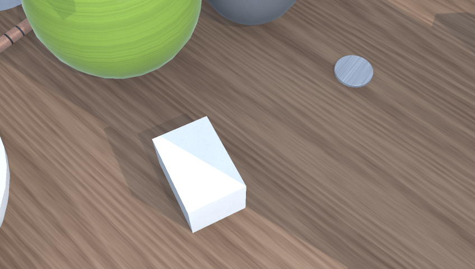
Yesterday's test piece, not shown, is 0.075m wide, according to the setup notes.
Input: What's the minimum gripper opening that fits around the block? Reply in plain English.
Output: Maybe 0.027m.
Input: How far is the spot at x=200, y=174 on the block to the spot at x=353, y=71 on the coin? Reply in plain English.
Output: About 0.106m, straight-line.
